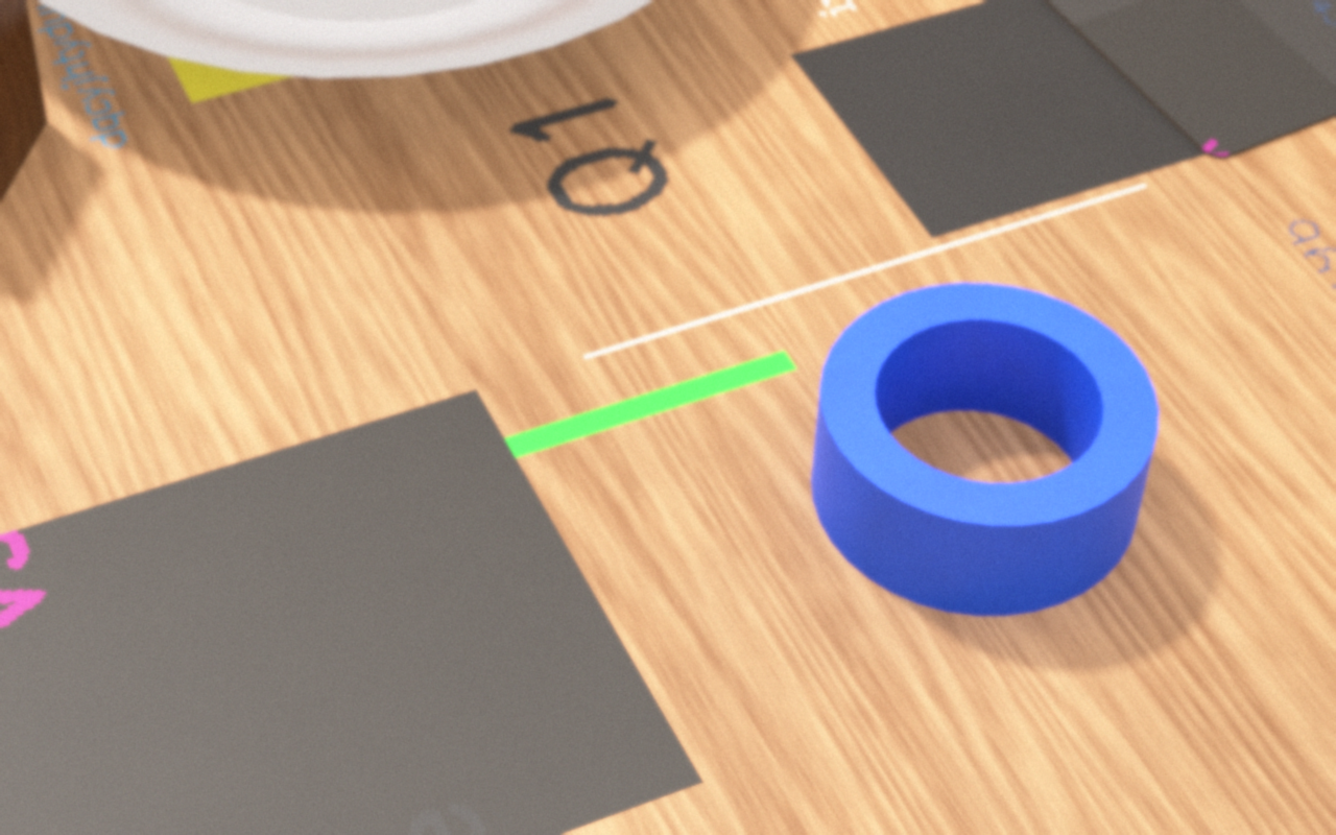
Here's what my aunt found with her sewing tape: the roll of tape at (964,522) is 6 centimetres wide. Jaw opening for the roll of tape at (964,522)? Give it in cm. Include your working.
Physical size ~ 6.0 cm (your figure)
Answer: 6.0 cm
